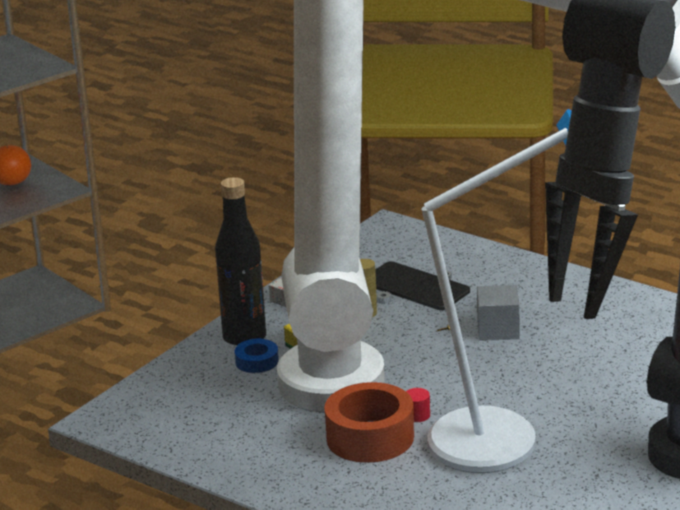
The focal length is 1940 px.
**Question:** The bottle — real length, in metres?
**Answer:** 0.23 m.

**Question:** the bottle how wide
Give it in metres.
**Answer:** 0.06 m.

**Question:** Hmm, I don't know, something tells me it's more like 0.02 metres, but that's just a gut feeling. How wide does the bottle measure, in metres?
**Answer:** 0.06 m.

